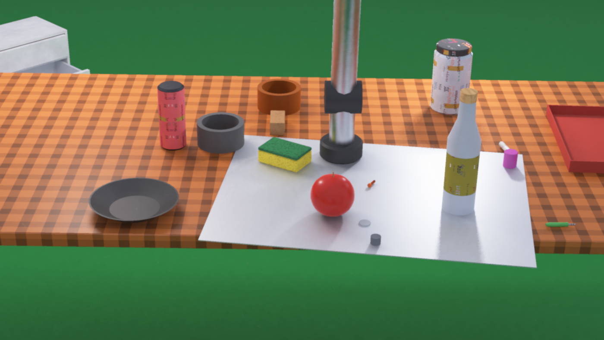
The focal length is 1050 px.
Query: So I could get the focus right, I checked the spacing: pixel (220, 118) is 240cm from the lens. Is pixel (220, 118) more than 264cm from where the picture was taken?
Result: Nope
